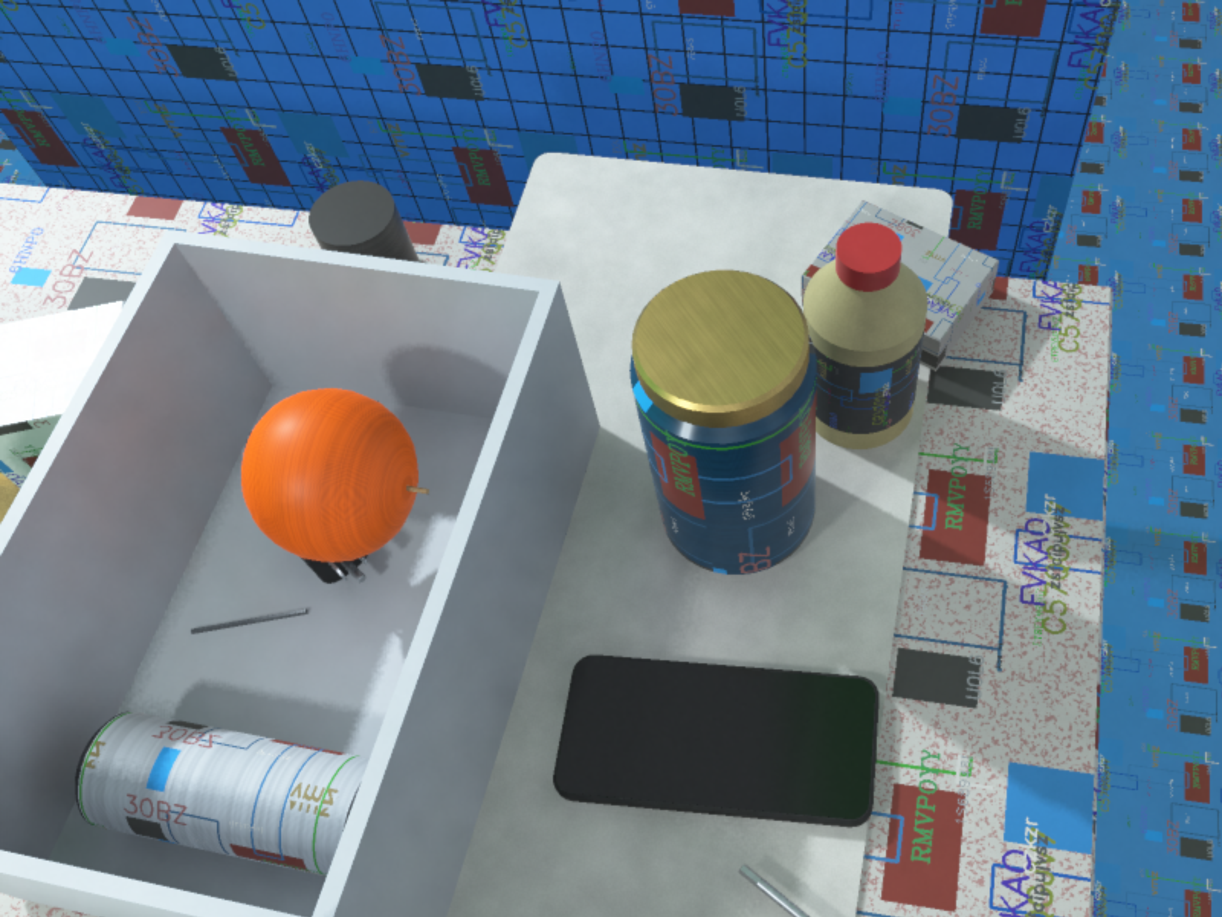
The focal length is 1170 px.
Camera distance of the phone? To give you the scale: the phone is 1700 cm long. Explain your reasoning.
1700 cm can't be right, so I'll go by the picture.
True span ≈ 14.8 cm
Opposite edges: (562, 725), (875, 753)
Span in pixels = √((875 - 562)² + (753 - 725)²) = 314 px
Depth = focal length · true span / span in pixels = 1170 · 14.8 / 314 = 55.1 cm
